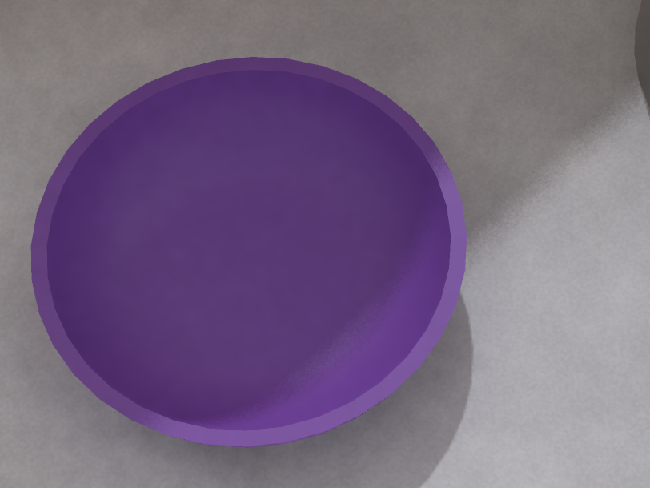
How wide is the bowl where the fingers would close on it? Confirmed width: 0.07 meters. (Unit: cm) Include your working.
True size = 7.0 cm (given)
There's nothing to calculate: the width is 7.0 cm.
